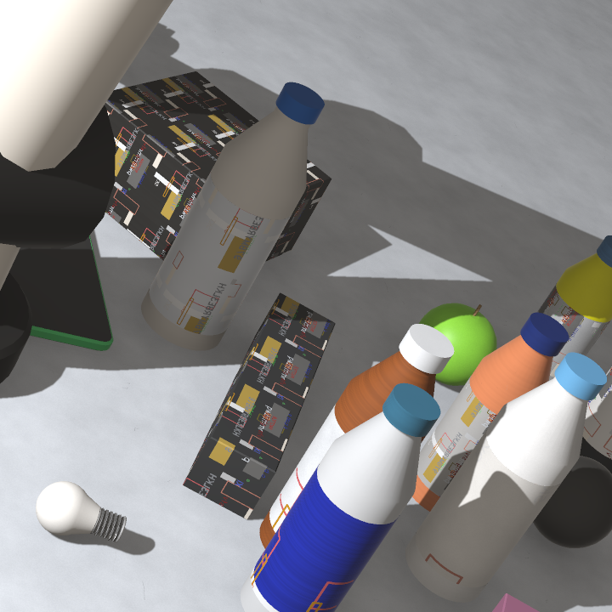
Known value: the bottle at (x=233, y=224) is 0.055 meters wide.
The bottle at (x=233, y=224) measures 0.055 meters across.
